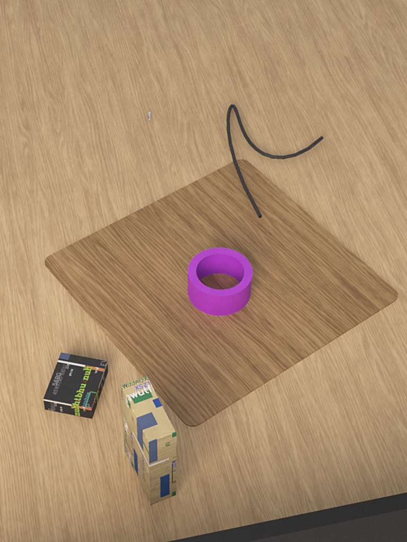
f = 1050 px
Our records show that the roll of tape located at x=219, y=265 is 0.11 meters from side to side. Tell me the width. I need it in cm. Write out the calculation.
Real span ≈ 11.0 cm (as stated)
No estimate is needed, so the answer is 11.0 cm.
